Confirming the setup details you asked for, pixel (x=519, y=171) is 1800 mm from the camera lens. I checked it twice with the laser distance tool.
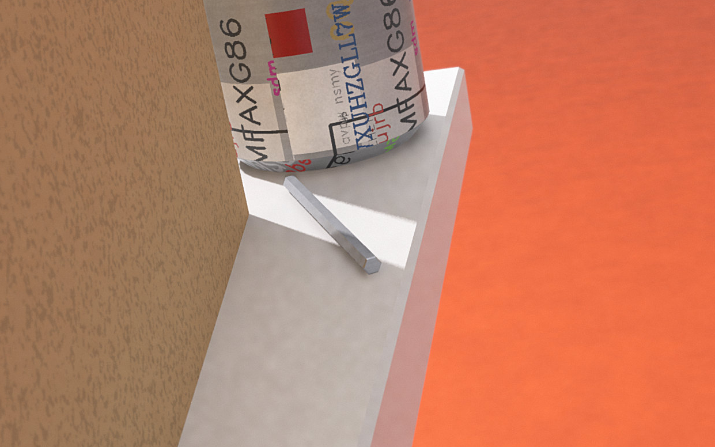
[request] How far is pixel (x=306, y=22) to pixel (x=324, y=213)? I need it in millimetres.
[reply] roughly 55 mm
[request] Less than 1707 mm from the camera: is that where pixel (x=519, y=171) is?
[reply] no
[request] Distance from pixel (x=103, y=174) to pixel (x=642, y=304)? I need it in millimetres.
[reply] roughly 1201 mm
